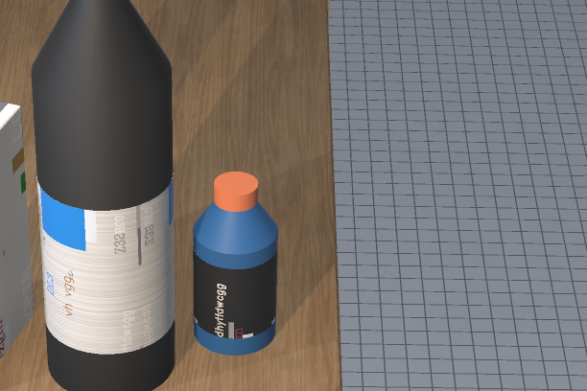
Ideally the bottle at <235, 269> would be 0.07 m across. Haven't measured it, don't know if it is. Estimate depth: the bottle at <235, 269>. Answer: 1.37 m.
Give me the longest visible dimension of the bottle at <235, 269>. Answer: 0.13 m.
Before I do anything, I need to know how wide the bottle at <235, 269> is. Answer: 0.06 m.
